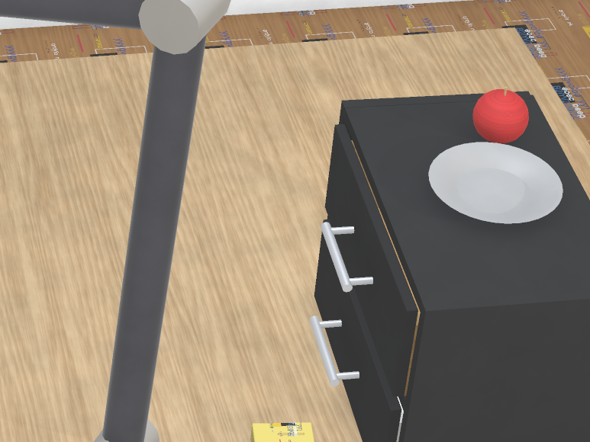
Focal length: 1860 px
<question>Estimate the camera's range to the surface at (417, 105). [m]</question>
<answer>2.15 metres.</answer>
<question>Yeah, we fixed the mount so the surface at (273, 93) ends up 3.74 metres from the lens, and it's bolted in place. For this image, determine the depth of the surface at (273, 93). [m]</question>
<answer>3.74 metres.</answer>
